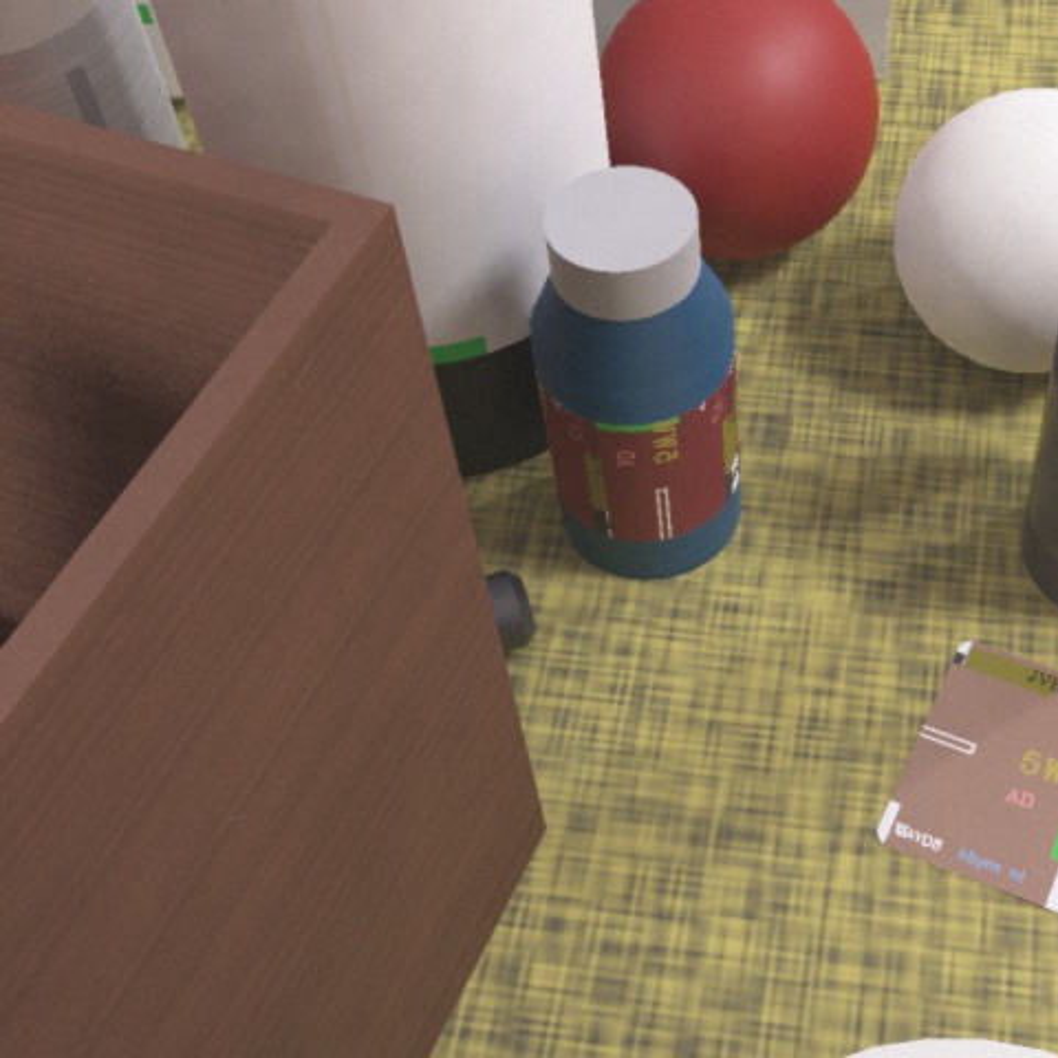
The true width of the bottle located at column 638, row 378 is 4 centimeters.
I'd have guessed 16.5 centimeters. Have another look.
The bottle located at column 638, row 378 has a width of 4 centimeters.
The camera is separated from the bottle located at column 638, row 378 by 33.4 centimeters.
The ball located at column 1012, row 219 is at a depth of 37.1 centimeters.
